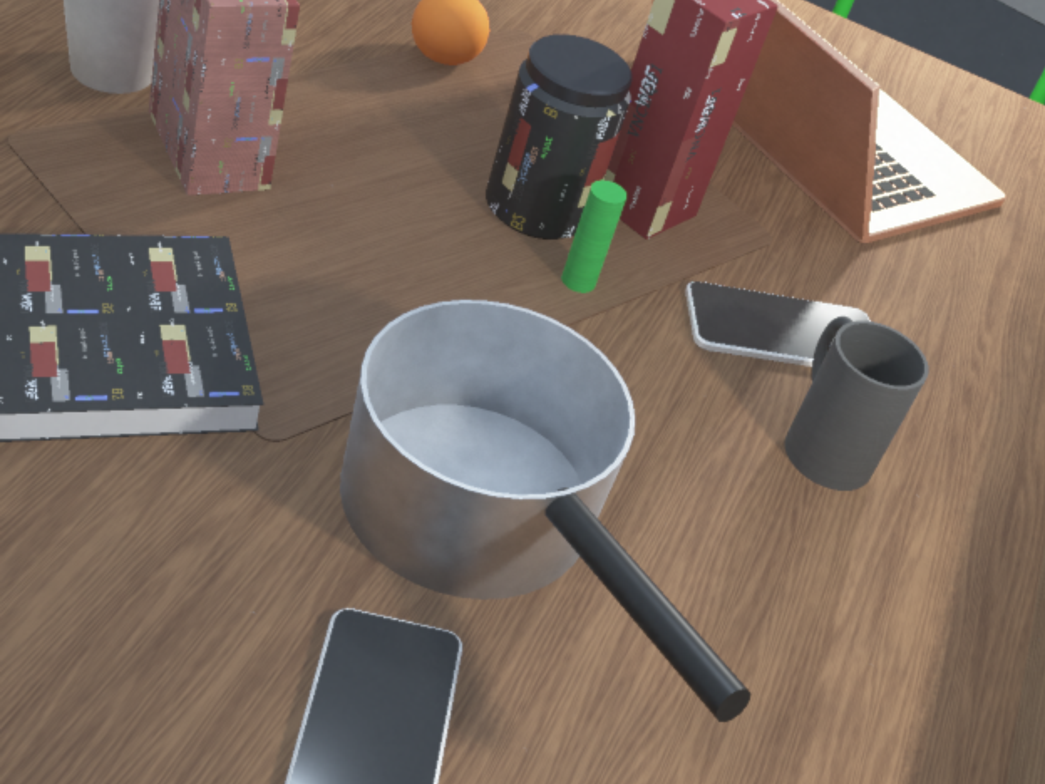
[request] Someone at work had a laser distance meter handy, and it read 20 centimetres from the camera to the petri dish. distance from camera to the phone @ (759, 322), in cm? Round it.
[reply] Somewhere near 116 centimetres.
